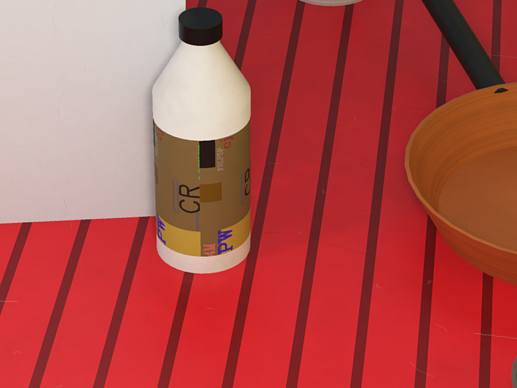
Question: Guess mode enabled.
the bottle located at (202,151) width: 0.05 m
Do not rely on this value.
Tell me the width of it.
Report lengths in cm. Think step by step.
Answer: Depth ≈ 144.7 cm
Edges: (153, 141), (250, 139)
Size in pixels = √((250 - 153)² + (141 - 139)²) = 97 px
Focal length ≈ 2080 px
Physical size = depth · size in pixels / focal length = 144.7 · 97 / 2080 = 6.7 cm
